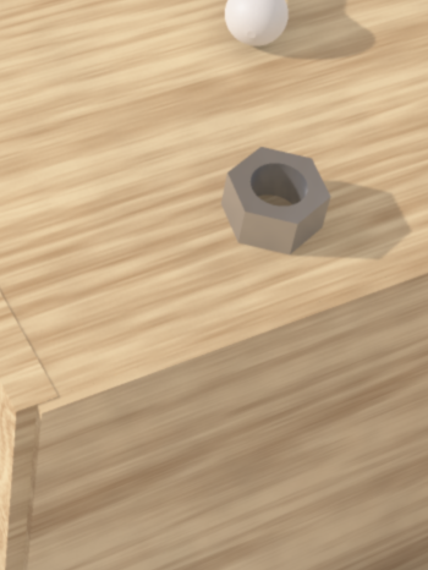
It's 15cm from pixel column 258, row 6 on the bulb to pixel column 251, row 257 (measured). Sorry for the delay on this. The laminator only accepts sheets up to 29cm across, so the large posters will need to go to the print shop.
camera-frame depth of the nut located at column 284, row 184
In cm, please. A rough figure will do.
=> 82cm
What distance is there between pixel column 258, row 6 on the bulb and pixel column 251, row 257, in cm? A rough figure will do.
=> 15cm
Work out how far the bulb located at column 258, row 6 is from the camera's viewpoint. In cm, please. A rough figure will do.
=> 87cm
